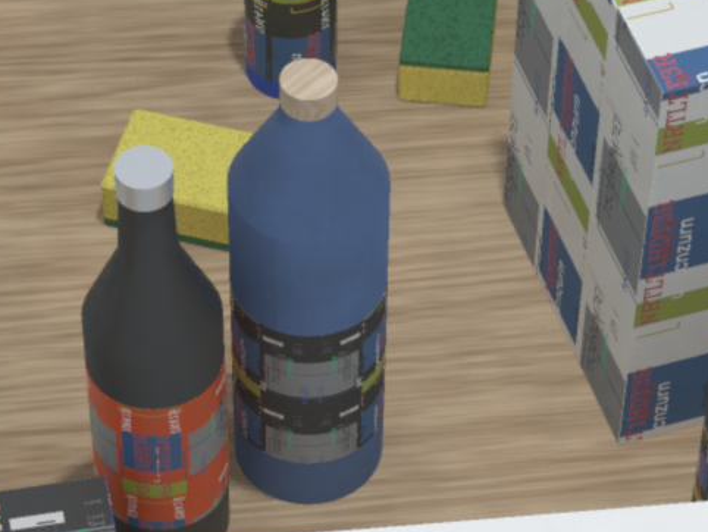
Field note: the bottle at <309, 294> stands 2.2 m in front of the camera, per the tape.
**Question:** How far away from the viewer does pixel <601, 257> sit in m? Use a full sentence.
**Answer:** The depth at pixel <601, 257> is 2.4 m.

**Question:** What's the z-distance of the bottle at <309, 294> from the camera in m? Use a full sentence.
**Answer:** The depth at the bottle at <309, 294> is 2.2 m.

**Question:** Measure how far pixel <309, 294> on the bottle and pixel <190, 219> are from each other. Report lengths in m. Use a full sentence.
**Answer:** As the crow flies, pixel <309, 294> on the bottle to pixel <190, 219> is 0.4 m.

